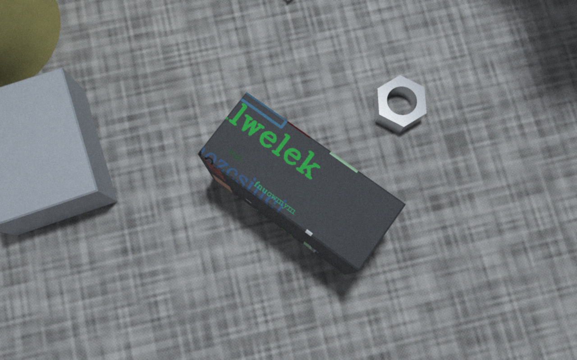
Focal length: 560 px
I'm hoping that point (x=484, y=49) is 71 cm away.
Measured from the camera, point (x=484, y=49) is 32 cm away.
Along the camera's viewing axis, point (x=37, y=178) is 27 cm out.
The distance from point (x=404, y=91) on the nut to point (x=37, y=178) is 20 cm.
